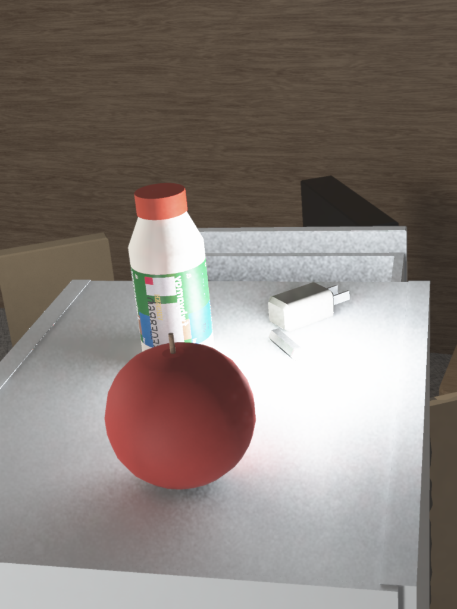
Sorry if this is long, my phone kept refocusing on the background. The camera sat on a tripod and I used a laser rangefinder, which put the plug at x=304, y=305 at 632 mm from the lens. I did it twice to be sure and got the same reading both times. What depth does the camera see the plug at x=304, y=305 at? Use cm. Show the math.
Depth = 63.2 cm (from the question)
No estimate is needed, so the answer is 63.2 cm.
